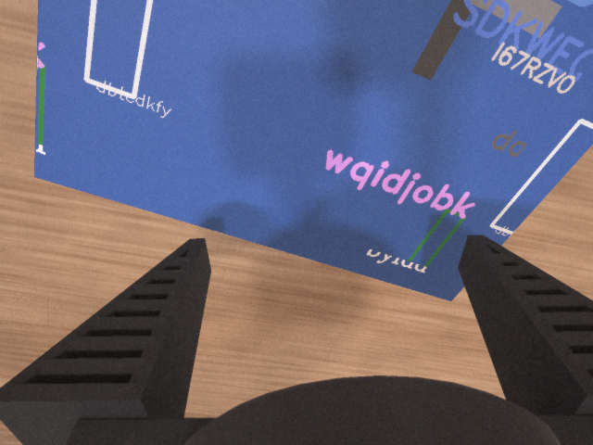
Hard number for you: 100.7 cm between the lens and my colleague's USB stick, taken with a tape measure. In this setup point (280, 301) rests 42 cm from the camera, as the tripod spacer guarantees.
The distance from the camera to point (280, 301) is 42 cm.
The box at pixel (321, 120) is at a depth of 17.2 cm.
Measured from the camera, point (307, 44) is 15.4 cm away.
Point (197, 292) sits 14.4 cm from the camera.
